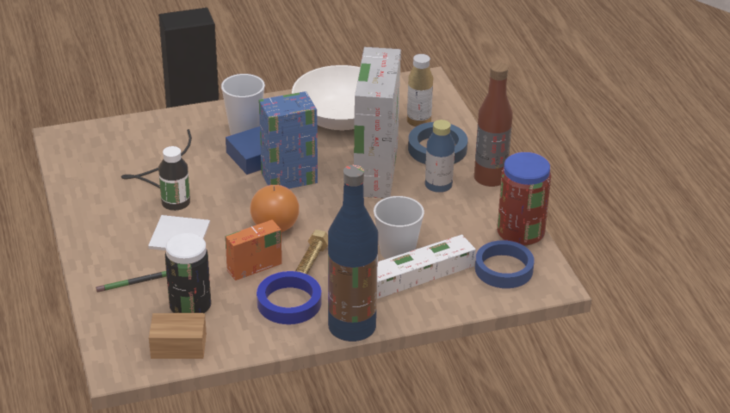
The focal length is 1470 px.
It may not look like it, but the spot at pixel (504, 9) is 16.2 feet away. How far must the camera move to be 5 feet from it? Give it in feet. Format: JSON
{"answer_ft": 11.2}
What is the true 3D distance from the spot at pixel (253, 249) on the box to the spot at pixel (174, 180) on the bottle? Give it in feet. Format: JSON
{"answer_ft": 0.7}
